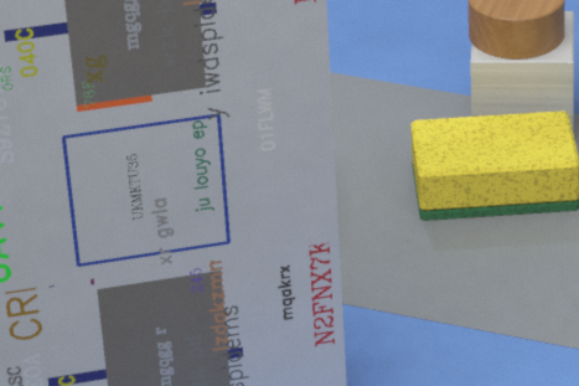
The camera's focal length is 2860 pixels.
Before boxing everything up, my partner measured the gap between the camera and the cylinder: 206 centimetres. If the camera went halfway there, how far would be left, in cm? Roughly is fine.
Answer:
That would be 103 centimetres.
